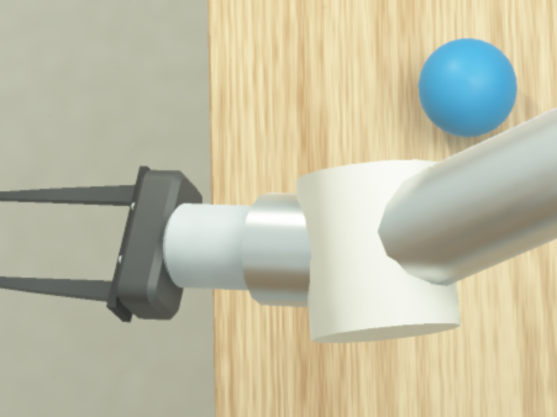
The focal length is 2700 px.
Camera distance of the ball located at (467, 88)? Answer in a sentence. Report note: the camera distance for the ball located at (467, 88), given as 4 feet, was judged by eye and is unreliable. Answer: That's 5.8 feet.
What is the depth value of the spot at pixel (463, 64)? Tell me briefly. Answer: 5.8 feet or so.
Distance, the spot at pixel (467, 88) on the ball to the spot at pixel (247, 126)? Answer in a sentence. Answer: My estimate is 0.5 feet.
